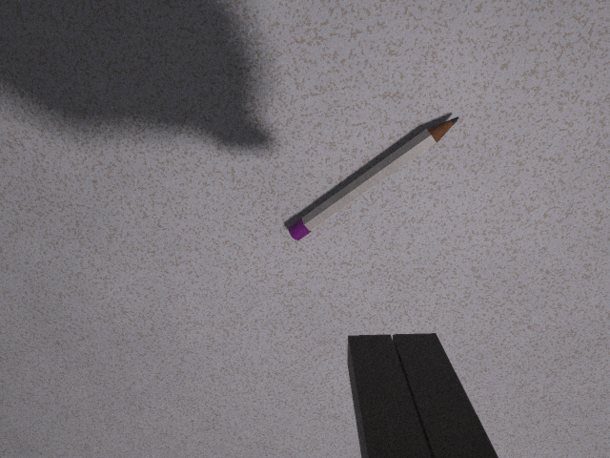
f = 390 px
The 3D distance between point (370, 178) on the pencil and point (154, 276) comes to 6.2 inches.
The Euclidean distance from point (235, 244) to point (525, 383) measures 9.4 inches.
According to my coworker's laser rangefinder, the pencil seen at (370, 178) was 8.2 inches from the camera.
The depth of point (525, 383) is 11.4 inches.
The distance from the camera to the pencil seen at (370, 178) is 8.2 inches.
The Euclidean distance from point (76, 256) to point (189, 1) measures 6.8 inches.
